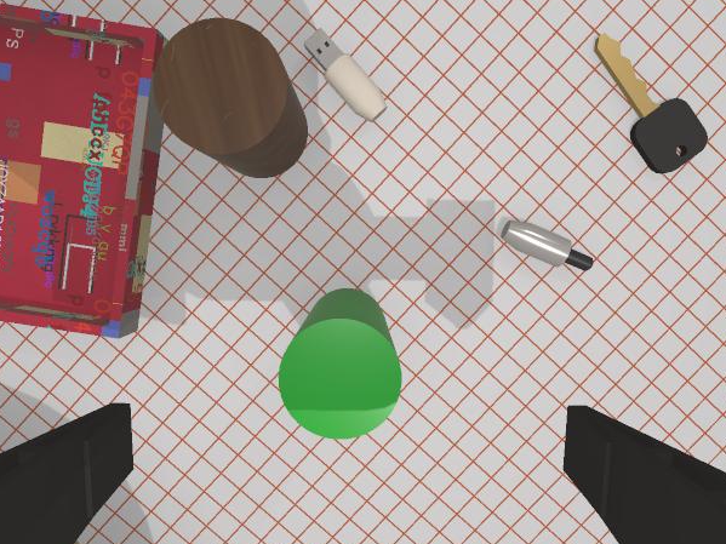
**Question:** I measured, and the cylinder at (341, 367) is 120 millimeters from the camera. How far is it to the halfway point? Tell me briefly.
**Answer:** Going by the figure you gave, it's 60 millimeters.

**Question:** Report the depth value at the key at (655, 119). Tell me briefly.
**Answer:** Depth: 183 millimeters.

